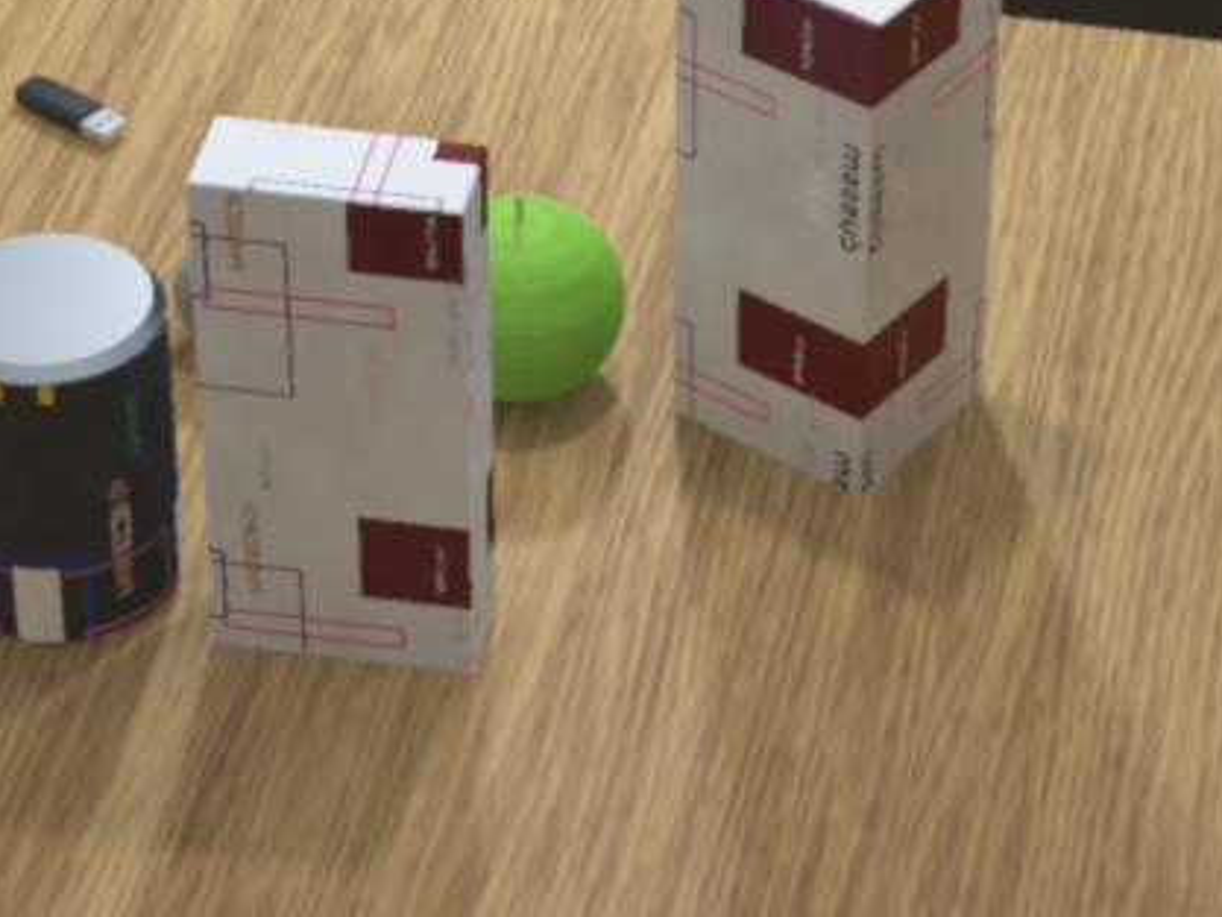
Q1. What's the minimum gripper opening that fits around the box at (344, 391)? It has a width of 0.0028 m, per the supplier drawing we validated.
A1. It looks closer to 0.09 m, so I'd double-check that 0.0028 m.

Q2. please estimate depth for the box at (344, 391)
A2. 1.54 m

